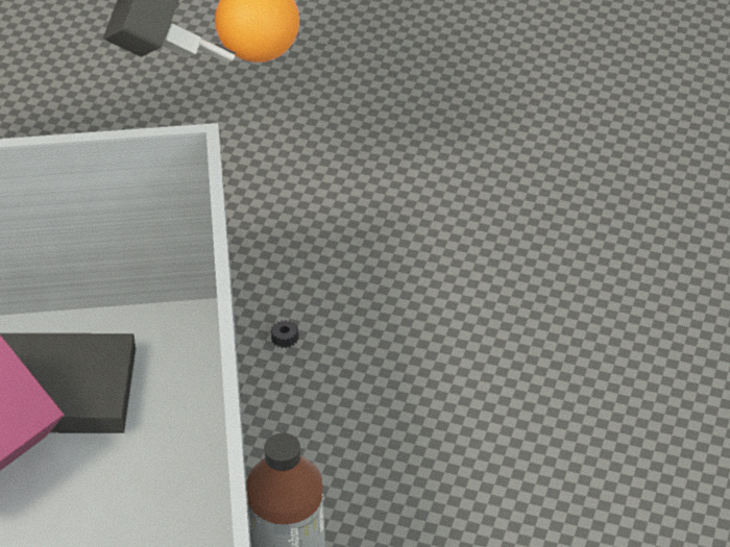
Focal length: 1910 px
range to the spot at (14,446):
1.7 metres
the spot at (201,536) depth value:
1.7 metres
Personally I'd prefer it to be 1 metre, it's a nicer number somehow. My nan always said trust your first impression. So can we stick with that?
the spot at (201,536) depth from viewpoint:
1.7 metres
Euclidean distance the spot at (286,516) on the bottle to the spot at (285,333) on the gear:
0.3 metres
